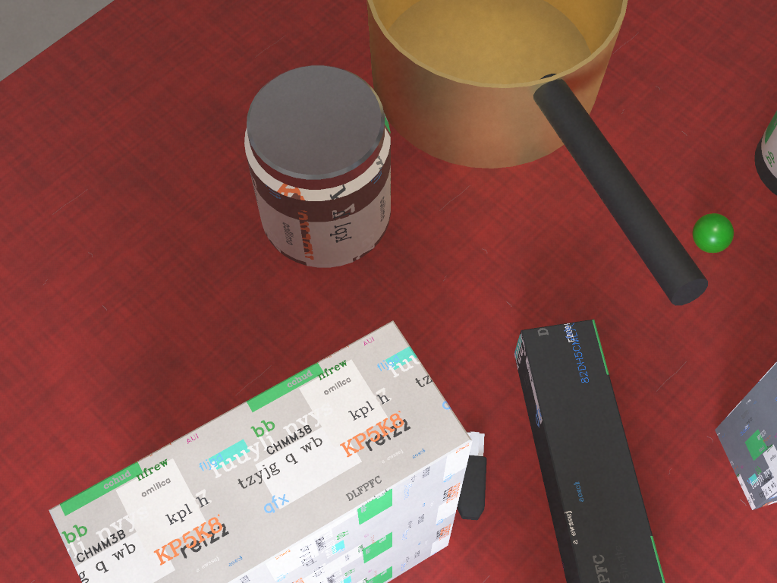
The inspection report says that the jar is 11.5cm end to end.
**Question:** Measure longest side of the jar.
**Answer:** It's 11.5cm, as stated.

